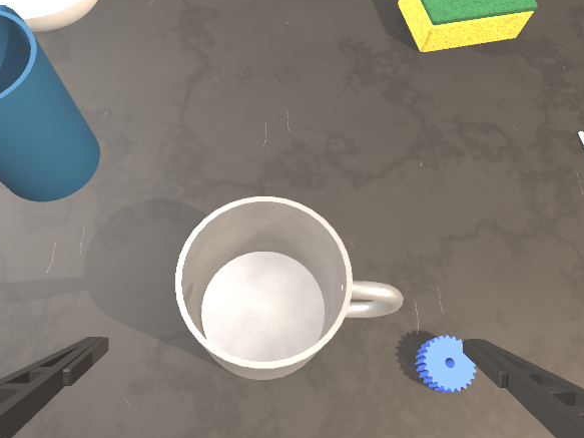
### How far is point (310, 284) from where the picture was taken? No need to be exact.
Estimated at 31 centimeters.

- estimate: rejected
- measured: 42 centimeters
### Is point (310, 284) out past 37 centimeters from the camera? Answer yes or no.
Yes.

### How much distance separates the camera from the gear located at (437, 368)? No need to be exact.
The camera is 38 centimeters from the gear located at (437, 368).

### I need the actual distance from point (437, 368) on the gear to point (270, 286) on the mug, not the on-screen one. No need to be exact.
16 centimeters

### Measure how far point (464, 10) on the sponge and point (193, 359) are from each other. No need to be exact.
It comes to 48 centimeters.

